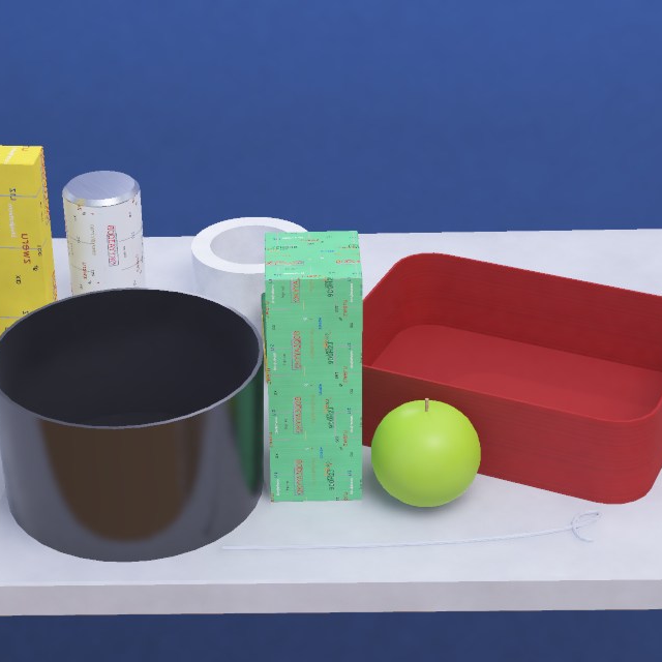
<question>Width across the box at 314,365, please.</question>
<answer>Around 0.07 meters, I'd say.</answer>
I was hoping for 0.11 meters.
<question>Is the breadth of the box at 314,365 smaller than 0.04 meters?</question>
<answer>No.</answer>
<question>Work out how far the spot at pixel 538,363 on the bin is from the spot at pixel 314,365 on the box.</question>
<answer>Looks like 0.29 meters.</answer>
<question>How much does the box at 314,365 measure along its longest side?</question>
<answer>Somewhere around 0.2 meters.</answer>
